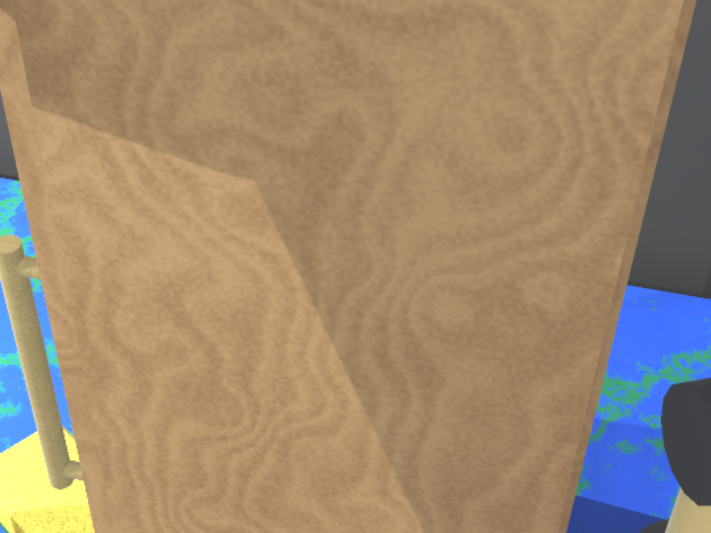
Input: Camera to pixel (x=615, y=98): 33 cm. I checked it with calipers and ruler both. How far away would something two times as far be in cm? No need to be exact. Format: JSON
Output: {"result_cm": 66}
